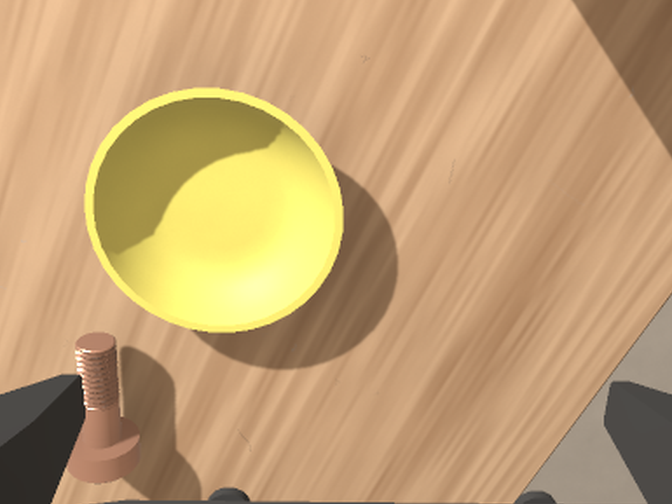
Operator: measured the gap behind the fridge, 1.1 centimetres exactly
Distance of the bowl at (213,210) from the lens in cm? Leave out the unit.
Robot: 25.7
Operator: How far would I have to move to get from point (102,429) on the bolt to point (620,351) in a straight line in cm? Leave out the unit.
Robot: 21.4
